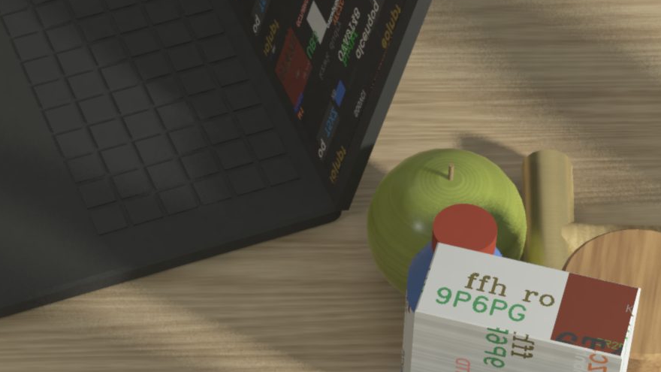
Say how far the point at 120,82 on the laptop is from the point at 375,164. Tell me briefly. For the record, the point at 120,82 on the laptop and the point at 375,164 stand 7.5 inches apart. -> According to the information above, 7.5 inches.
